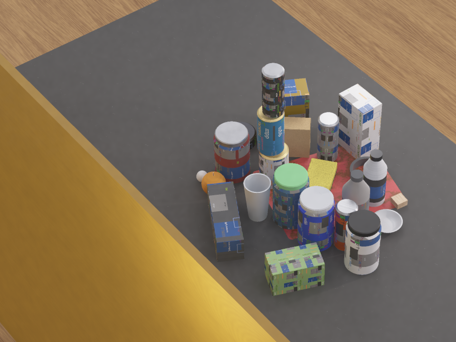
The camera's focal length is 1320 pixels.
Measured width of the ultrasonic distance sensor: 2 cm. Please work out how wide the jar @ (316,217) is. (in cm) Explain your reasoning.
Distance from the camera ≈ 307.6 cm
Endpoints: (298, 218), (334, 219)
Apparent size = √((334 - 298)² + (219 - 218)²) = 36 px
Physical size = distance from the camera × apparent size / focal length = 307.6 × 36 / 1320 = 8.4 cm
